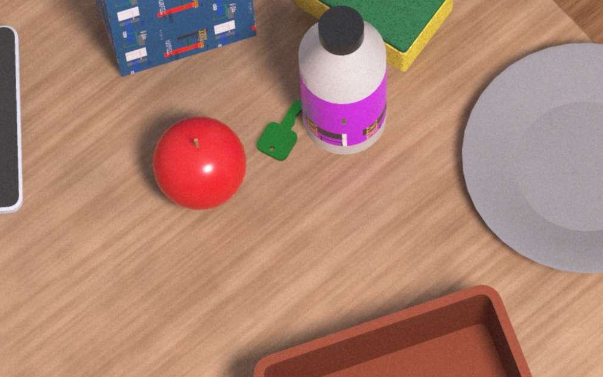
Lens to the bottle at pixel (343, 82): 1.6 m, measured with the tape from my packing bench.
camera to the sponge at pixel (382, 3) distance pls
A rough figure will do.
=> 1.7 m.
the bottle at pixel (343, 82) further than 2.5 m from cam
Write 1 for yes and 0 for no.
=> 0
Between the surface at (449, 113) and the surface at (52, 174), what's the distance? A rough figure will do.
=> 0.2 m.
